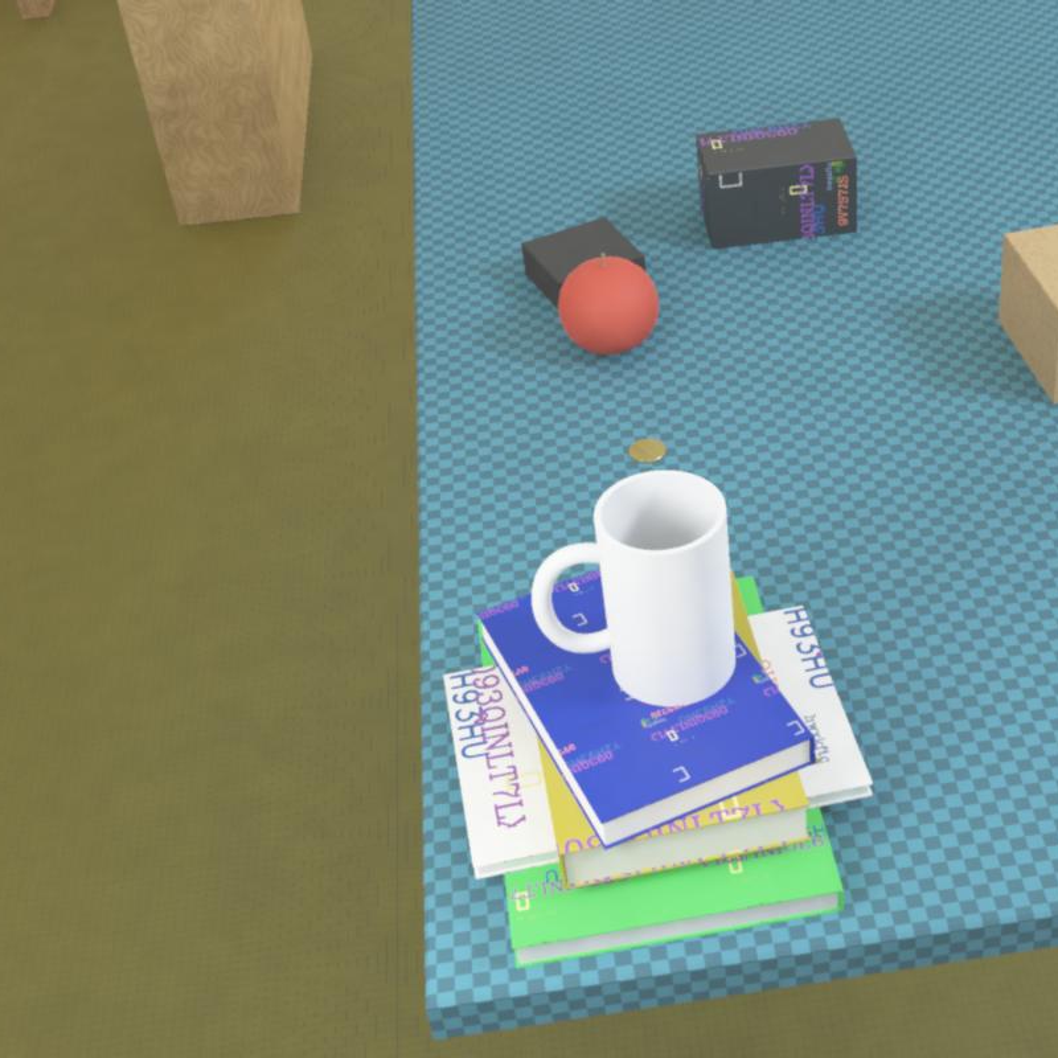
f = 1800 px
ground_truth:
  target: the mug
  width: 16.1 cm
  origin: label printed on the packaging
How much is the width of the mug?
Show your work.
Real span = 16.1 cm, as given
So the width is 16.1 cm.
